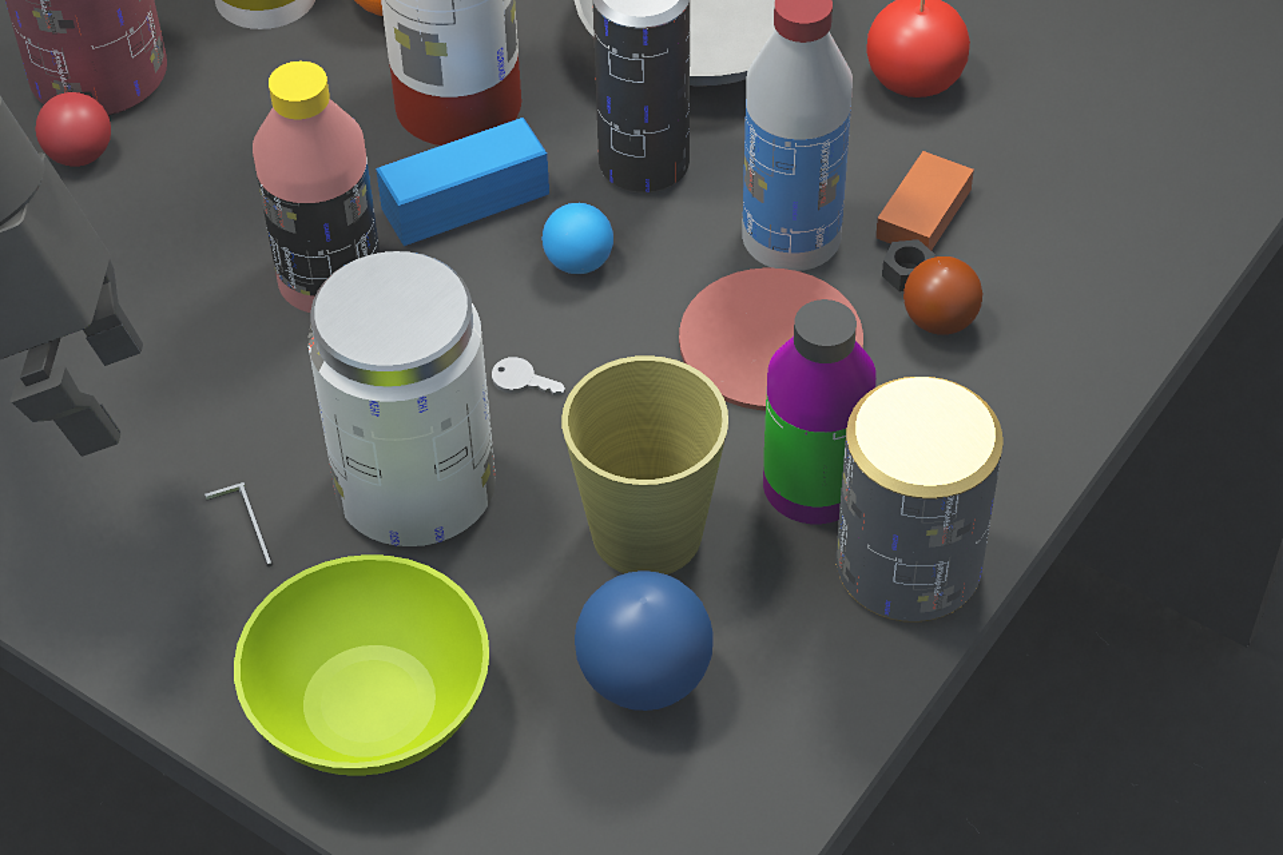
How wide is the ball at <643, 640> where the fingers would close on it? Roughly 65 mm
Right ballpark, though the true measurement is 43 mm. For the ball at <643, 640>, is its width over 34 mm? Yes
